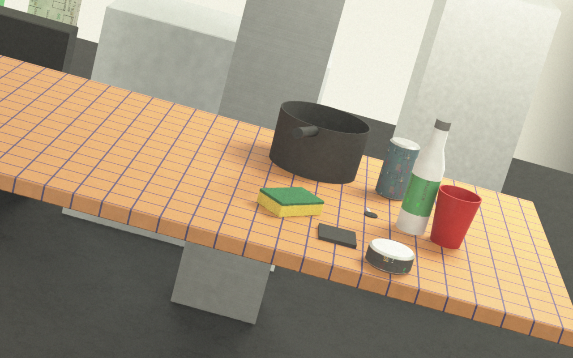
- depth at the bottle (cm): 228
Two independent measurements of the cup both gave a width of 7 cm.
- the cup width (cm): 7
